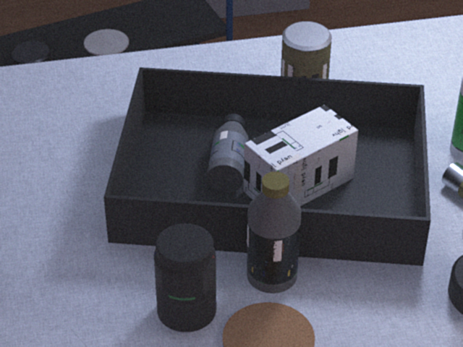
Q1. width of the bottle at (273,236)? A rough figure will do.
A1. I'd estimate 6cm.

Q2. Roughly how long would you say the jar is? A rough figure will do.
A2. 12cm, roughly.

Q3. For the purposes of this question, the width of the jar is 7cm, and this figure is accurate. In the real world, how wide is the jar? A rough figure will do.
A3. The answer is 7cm.

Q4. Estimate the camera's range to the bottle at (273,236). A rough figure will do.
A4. The camera is 130cm from the bottle at (273,236).

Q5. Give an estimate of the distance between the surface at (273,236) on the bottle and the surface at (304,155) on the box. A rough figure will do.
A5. It comes to 16cm.

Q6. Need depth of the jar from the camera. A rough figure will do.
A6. The depth is 125cm.

